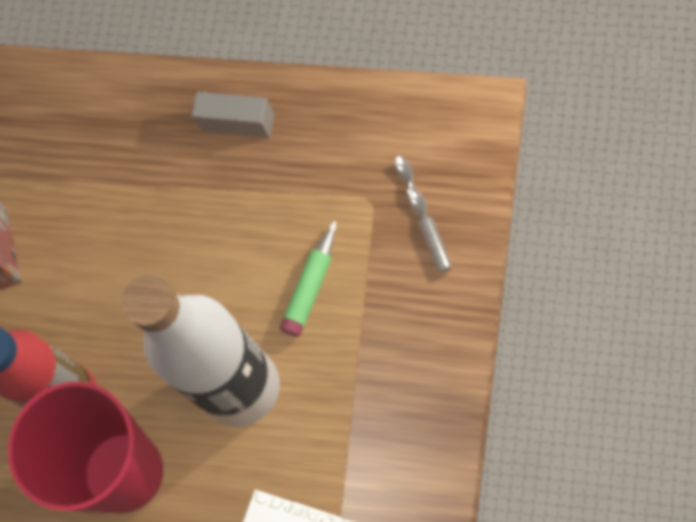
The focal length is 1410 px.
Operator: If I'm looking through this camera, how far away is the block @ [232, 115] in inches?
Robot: about 42 in
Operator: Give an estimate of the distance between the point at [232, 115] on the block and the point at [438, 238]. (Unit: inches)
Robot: about 7 in
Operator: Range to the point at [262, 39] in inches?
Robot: about 81 in
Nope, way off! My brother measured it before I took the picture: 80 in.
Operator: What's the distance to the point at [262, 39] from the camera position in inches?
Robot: 80 in
